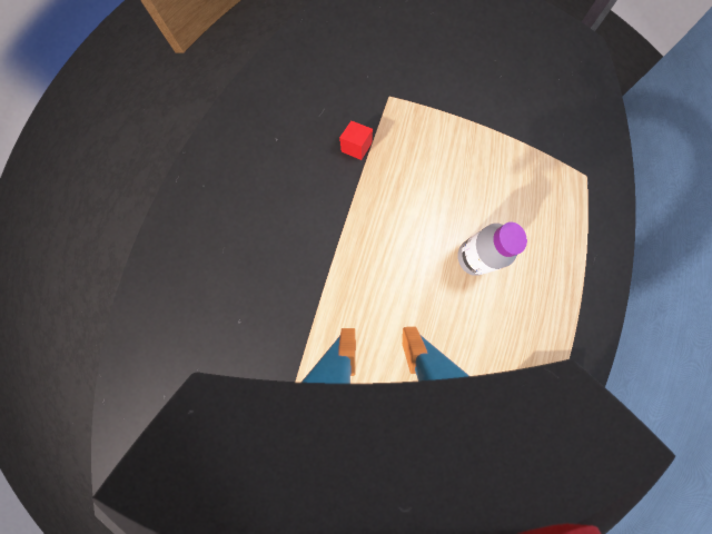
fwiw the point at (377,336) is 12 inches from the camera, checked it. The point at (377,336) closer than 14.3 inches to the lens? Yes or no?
Yes.
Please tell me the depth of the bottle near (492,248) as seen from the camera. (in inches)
9.4 inches.
